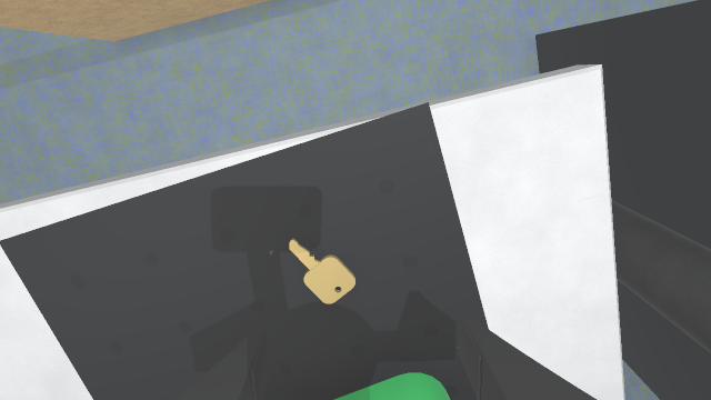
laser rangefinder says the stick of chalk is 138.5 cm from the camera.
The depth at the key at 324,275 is 24.3 cm.
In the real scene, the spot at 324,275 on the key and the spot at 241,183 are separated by 6.9 cm, point to point.
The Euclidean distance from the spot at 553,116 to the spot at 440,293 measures 11.6 cm.
